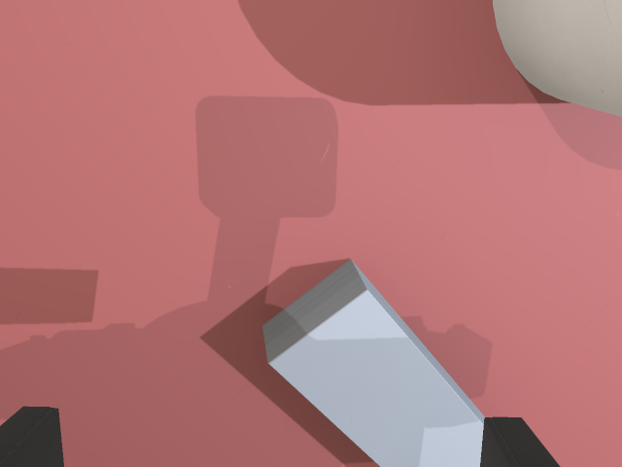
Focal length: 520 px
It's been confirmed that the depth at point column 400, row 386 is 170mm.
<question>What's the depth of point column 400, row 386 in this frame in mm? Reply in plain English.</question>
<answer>The camera is 170mm from point column 400, row 386.</answer>
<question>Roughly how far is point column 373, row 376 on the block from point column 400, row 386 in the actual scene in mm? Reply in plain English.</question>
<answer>It comes to 11mm.</answer>
